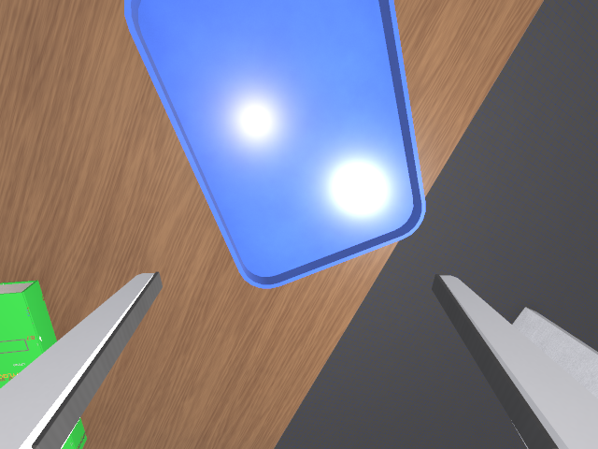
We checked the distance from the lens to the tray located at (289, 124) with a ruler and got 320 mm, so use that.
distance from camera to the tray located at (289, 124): 320 mm.
